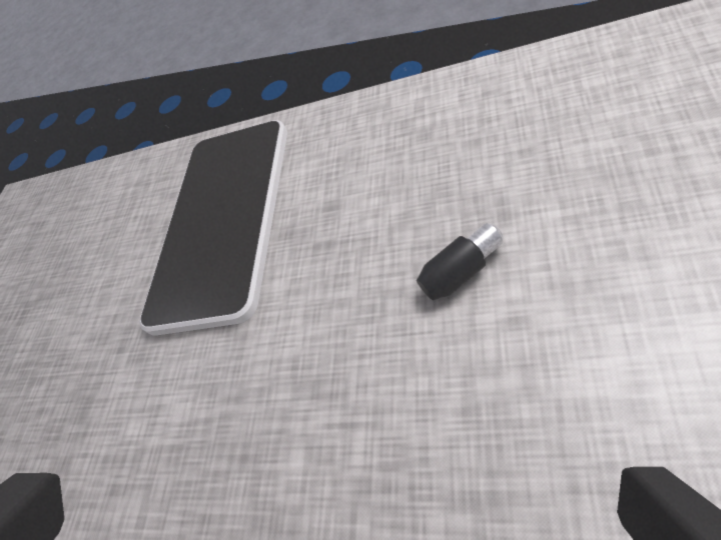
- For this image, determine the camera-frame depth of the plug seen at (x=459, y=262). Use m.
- The camera is 0.209 m from the plug seen at (x=459, y=262).
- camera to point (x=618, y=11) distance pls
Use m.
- I'd say 0.281 m.
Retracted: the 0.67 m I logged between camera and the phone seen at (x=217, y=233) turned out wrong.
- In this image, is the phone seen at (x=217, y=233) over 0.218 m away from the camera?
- Yes.
